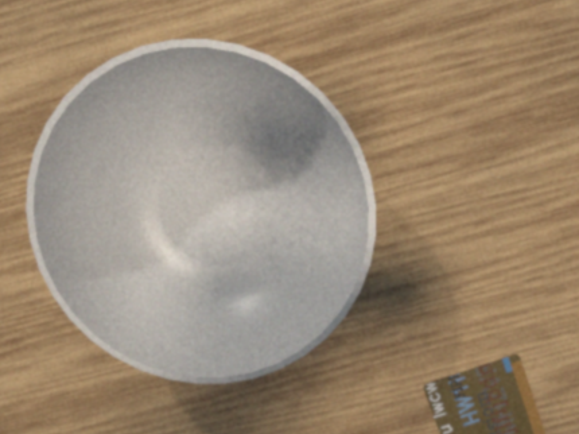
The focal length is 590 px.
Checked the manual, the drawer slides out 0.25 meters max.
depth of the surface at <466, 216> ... 0.291 meters.
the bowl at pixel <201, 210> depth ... 0.295 meters.
